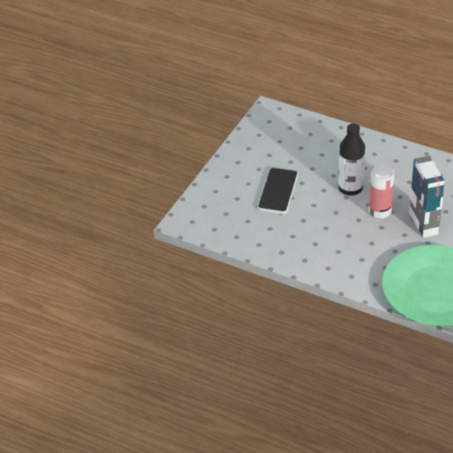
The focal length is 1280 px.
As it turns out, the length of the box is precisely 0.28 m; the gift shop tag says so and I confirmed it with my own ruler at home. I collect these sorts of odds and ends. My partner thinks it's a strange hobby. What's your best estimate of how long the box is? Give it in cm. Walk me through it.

Actual size ≈ 28.0 cm (from the question)
So the length is 28.0 cm.
